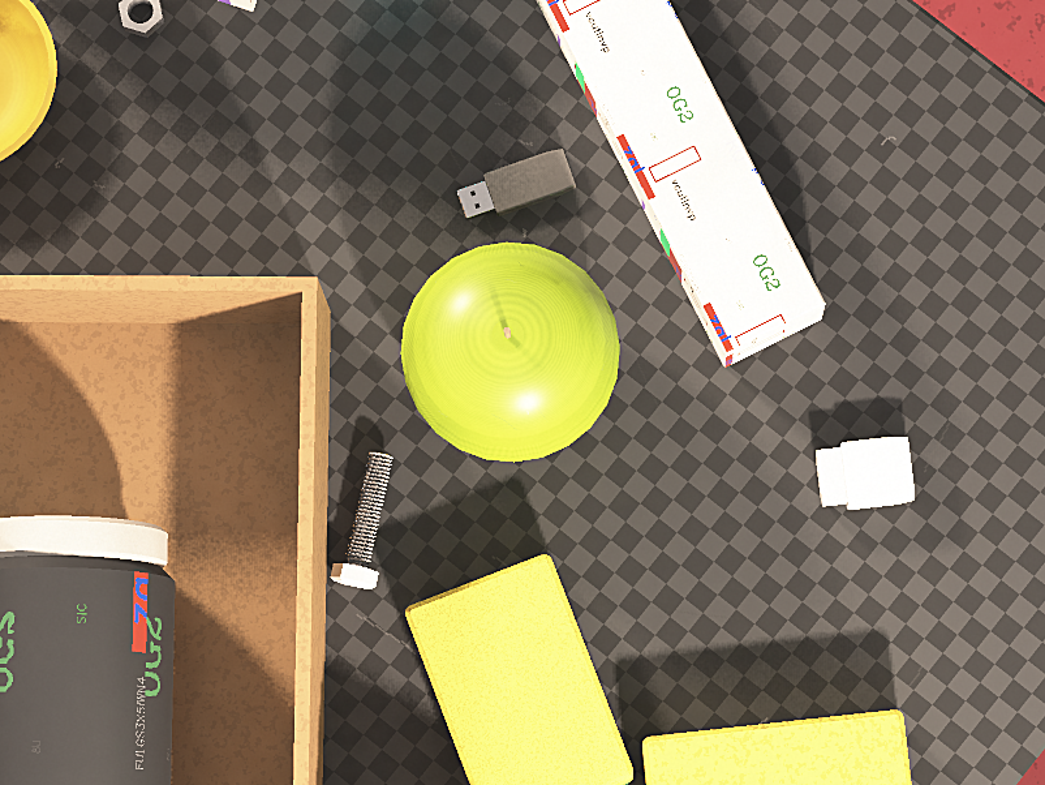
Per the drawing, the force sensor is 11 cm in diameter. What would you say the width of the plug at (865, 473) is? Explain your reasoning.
Depth ≈ 170.4 cm
Opposite edges: (861, 441), (868, 506)
Apparent size = √((868 - 861)² + (506 - 441)²) = 65 px
Focal length ≈ 4380 px
Actual size = depth · apparent size / focal length = 170.4 · 65 / 4380 = 2.5 cm
